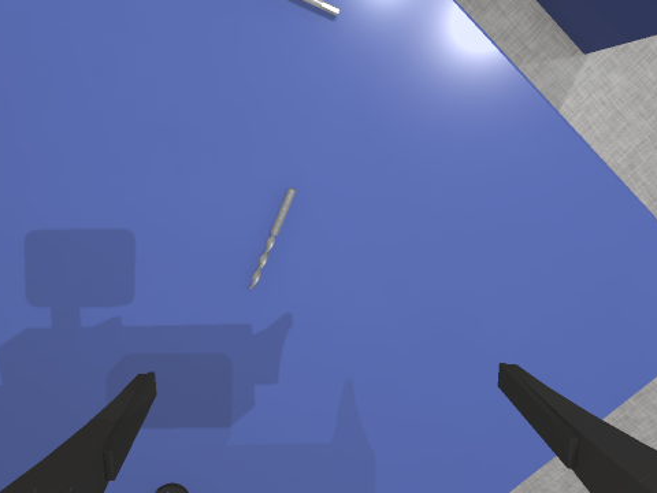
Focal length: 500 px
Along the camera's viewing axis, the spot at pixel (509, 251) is 31.2 centimetres out.
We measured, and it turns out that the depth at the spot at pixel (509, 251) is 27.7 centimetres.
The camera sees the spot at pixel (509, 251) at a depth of 27.7 centimetres.
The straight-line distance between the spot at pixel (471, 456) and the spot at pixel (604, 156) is 76.7 centimetres.
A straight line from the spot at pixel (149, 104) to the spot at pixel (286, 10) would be 8.3 centimetres long.
